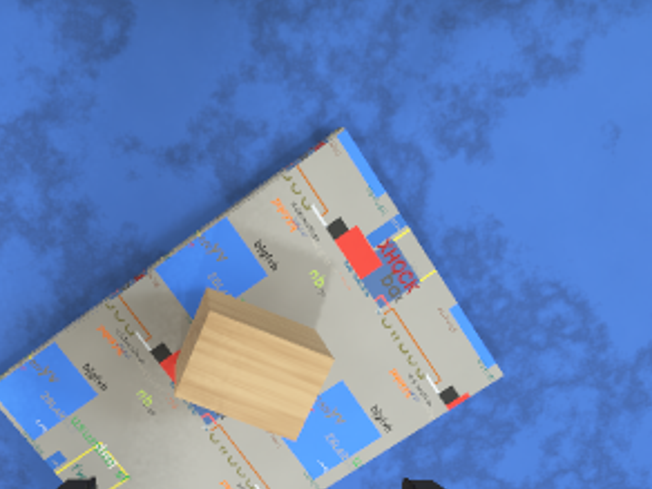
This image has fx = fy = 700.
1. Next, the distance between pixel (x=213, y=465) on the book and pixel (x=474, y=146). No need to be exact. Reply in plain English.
That's roughly 16 centimetres.
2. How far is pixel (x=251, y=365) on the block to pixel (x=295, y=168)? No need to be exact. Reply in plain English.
Roughly 8 centimetres in a straight line.
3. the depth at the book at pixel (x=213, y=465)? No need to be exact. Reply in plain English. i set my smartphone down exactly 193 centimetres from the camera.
28 centimetres or so.
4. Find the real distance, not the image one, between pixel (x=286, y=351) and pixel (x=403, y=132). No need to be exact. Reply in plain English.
10 centimetres or so.
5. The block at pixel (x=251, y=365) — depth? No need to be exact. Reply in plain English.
Somewhere near 24 centimetres.
